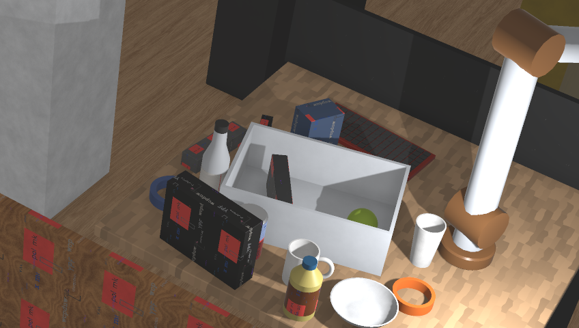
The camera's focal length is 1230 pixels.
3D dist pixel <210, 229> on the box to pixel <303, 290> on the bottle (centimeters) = 23
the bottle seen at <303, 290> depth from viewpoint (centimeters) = 246
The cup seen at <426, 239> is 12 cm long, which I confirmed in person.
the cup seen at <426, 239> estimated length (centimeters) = 12
